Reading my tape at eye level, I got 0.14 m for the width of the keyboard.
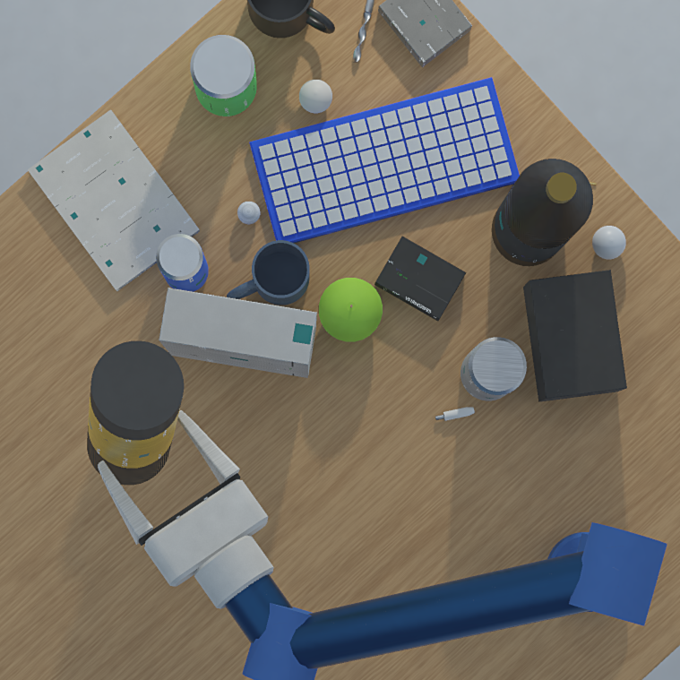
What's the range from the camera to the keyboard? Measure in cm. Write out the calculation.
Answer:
Physical size = 14.0 cm, as given
Opposite edges: (371, 109), (399, 214)
Size in the image = √((399 − 371)² + (214 − 109)²) = 109 px
Focal length ≈ 1950 px
Depth = focal length × physical size ÷ size in the image = 1950 × 14.0 ÷ 109 = 250.5 cm
